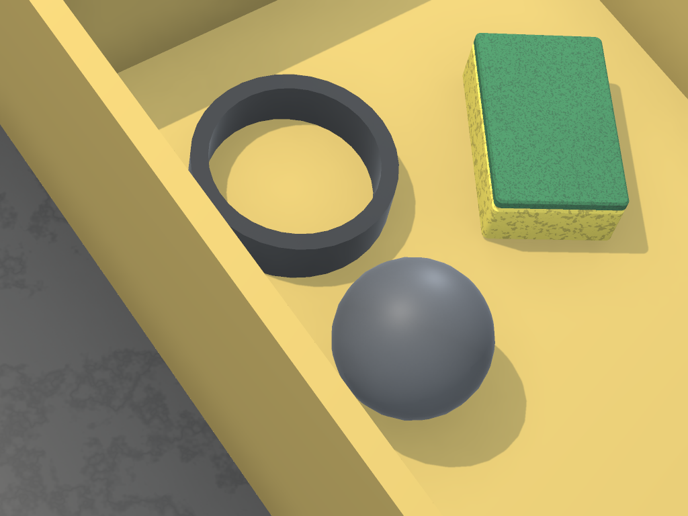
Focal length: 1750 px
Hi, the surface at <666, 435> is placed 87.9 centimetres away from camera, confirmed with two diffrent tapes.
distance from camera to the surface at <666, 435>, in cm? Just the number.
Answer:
87.9
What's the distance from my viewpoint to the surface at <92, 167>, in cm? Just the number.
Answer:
82.2
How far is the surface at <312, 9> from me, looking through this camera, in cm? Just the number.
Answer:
98.5
